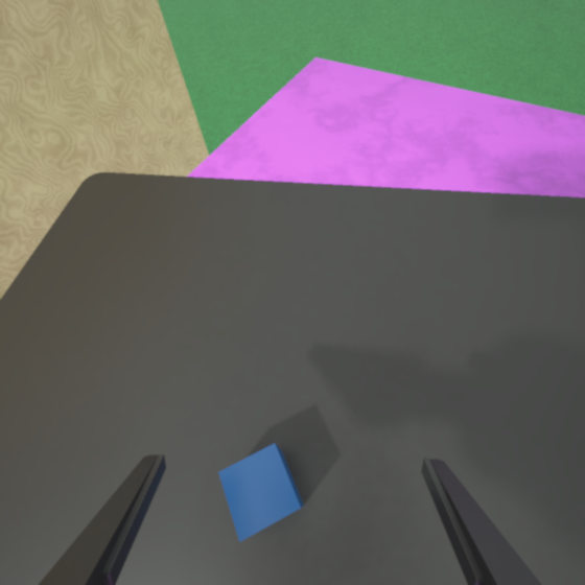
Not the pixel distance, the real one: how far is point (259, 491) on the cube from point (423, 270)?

7.4 inches

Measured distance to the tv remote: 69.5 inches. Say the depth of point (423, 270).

10 inches

